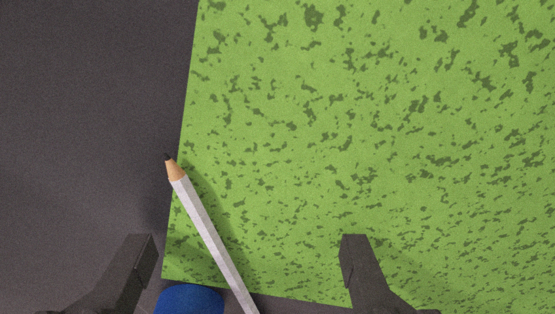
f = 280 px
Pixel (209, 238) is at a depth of 11.9 cm.
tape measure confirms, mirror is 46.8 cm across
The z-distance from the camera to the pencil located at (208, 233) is 11.7 cm.
